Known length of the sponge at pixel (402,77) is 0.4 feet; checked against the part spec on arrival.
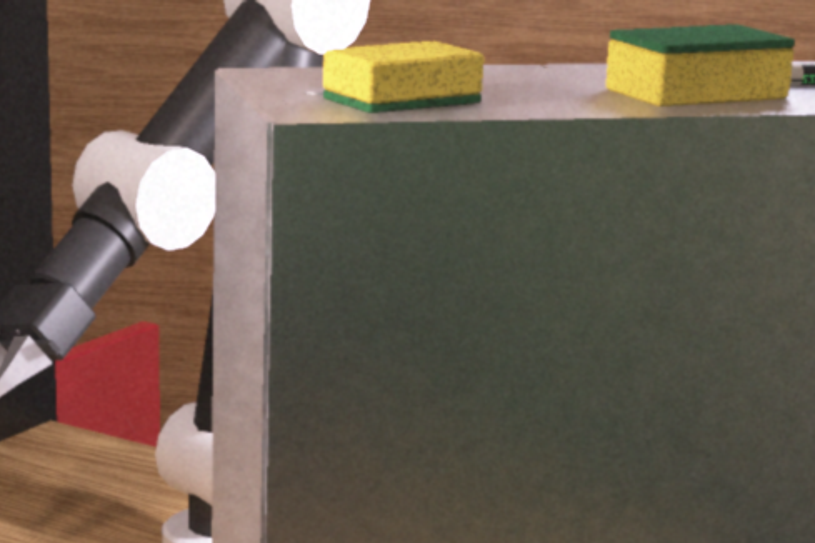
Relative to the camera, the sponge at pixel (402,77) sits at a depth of 5.1 feet.
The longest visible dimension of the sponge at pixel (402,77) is 0.4 feet.
